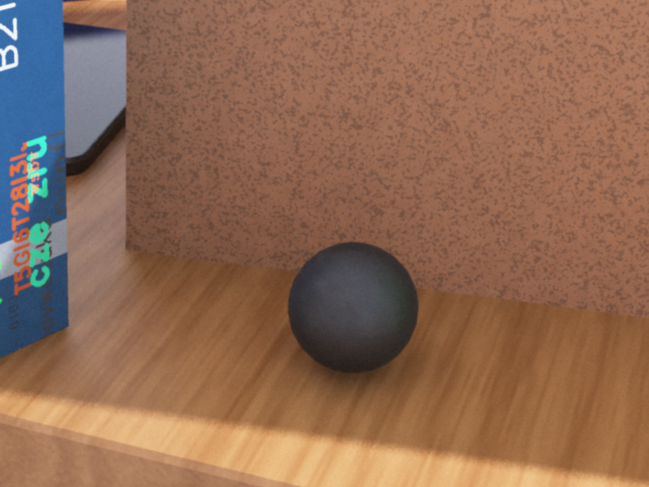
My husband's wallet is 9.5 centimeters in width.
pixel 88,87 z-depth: 66.8 centimeters.
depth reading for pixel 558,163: 51 centimeters.
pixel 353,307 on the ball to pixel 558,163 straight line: 10 centimeters.
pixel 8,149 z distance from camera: 45 centimeters.
